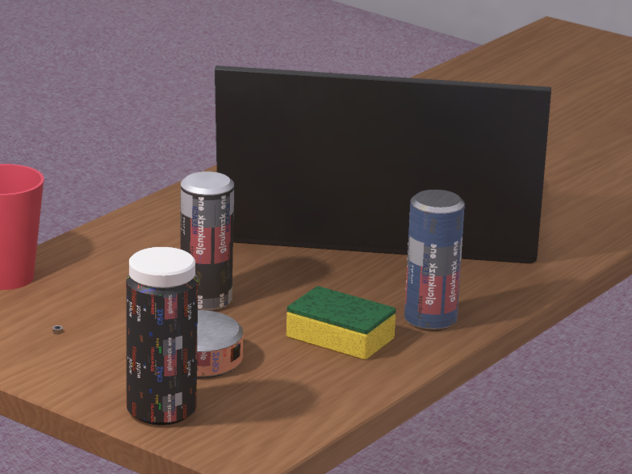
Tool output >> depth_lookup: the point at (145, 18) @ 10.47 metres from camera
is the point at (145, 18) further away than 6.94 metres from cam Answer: yes
